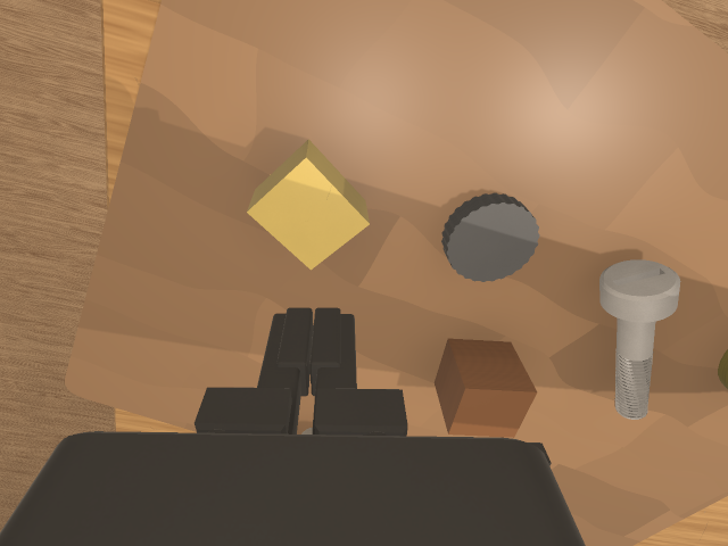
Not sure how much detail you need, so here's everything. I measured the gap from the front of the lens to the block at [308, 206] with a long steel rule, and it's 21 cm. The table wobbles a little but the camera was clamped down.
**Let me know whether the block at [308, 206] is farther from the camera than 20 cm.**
Yep

